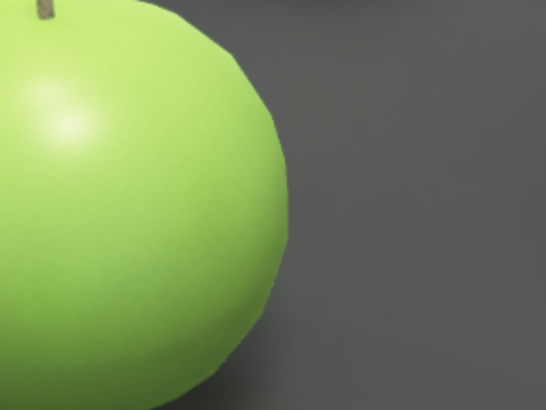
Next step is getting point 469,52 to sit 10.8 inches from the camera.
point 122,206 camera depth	6.3 inches
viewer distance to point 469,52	12.1 inches
